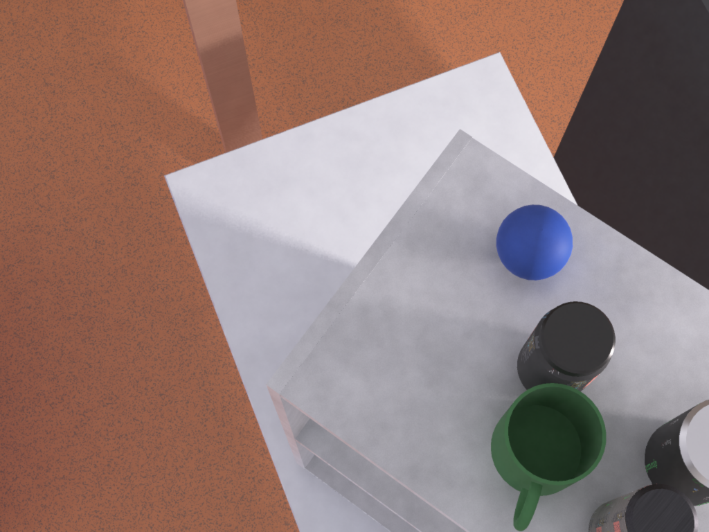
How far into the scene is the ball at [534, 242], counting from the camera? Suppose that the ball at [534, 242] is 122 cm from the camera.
122 cm.
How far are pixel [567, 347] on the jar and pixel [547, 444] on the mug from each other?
17 cm.
